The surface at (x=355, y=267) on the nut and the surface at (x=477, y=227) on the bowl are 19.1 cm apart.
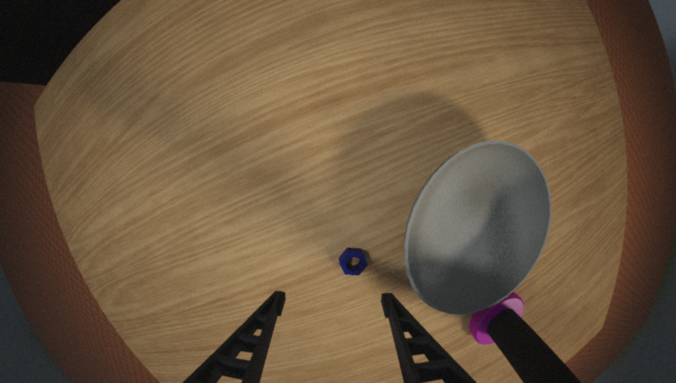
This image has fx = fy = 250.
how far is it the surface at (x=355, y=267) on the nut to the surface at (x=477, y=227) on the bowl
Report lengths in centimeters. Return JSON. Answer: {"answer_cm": 19.1}
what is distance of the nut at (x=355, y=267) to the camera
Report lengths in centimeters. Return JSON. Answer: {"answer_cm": 33.4}
